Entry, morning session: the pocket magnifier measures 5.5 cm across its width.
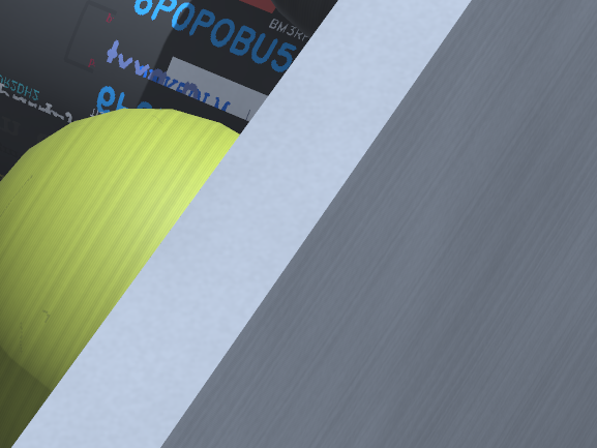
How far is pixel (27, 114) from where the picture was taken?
47.7 cm.
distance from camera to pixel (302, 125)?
31.2 cm.
